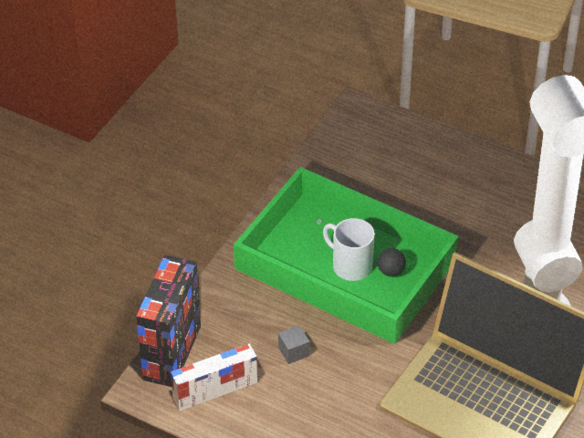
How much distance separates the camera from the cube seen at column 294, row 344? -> Close to 11.2 feet.
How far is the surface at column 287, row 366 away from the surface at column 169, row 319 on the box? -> Estimated: 1 foot.
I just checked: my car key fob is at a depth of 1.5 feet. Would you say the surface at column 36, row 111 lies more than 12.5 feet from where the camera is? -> yes
